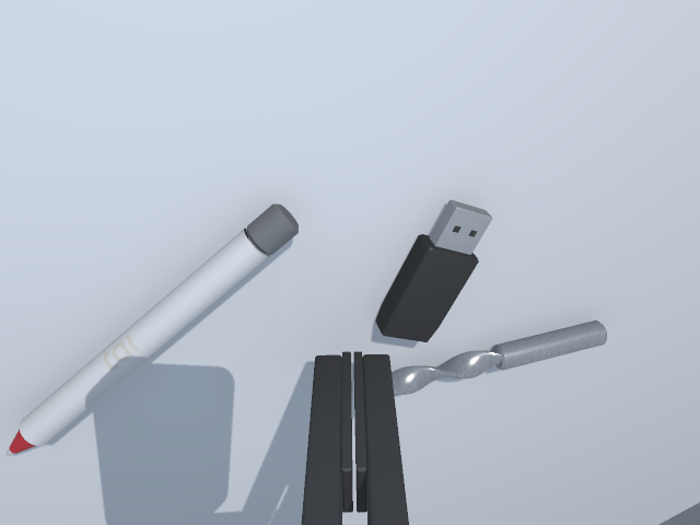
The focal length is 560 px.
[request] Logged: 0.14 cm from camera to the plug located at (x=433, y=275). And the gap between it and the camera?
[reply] I think there's been a mix-up: it looks like 14.7 cm, not 0.14 cm.
